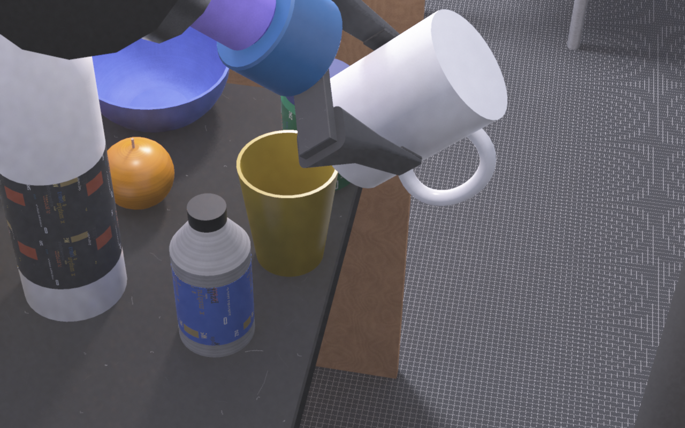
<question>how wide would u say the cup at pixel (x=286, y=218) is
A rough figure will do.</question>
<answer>8 cm.</answer>
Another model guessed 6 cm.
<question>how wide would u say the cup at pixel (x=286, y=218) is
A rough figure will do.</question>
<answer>8 cm.</answer>
